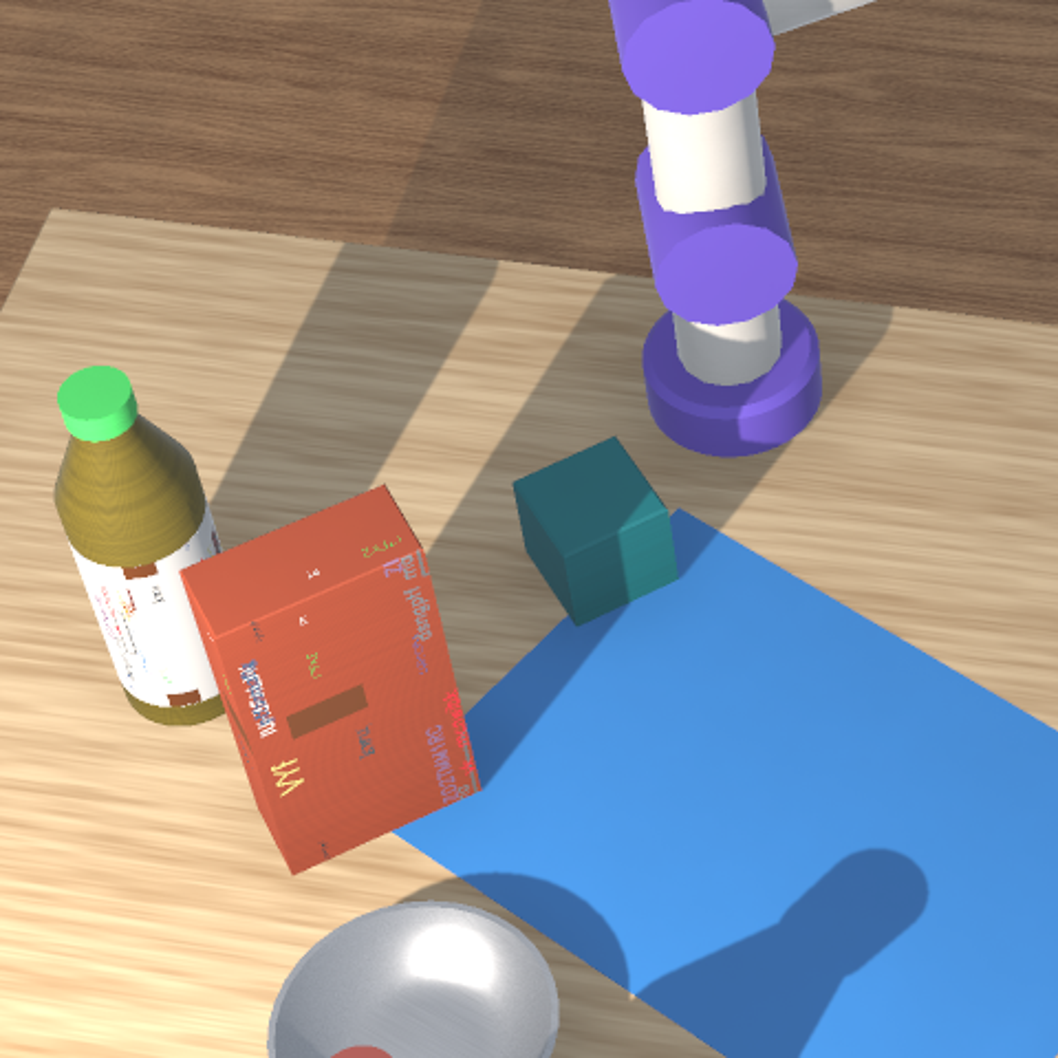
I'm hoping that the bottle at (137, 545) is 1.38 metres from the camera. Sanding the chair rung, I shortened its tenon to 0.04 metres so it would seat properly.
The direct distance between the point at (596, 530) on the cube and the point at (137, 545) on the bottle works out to 0.2 metres.
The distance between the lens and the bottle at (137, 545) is 1.37 metres.
